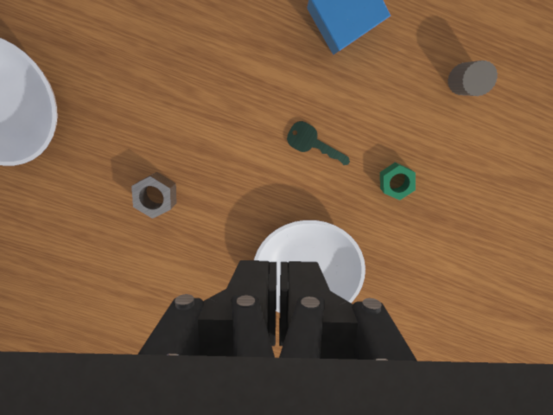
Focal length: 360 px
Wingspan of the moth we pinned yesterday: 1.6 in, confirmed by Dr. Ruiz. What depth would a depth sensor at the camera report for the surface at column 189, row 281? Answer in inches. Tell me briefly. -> That's 13.7 in.
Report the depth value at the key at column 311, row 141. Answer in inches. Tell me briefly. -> Estimated at 11.8 in.
